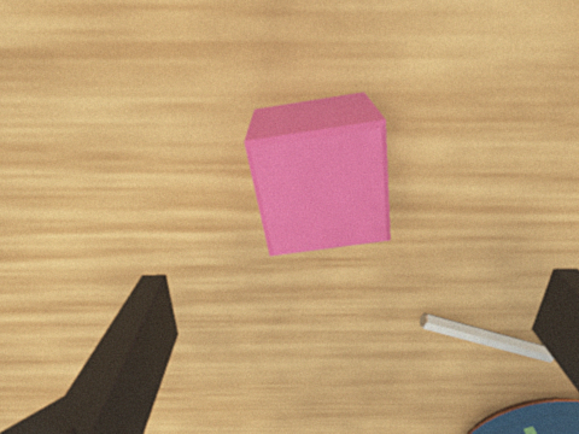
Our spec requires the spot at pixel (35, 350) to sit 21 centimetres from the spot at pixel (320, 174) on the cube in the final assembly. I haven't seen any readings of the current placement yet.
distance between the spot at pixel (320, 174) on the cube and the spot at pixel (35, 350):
15.7 centimetres
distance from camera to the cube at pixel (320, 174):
9.6 centimetres
